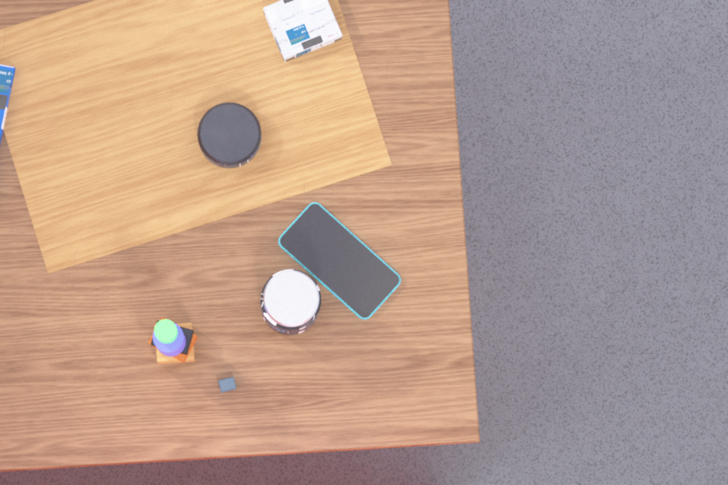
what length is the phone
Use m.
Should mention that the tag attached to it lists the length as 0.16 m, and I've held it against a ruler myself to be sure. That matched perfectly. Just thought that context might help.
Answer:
0.16
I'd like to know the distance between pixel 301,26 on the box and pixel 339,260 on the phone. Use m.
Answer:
0.32
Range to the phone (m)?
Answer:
2.88
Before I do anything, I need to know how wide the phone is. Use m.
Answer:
0.08
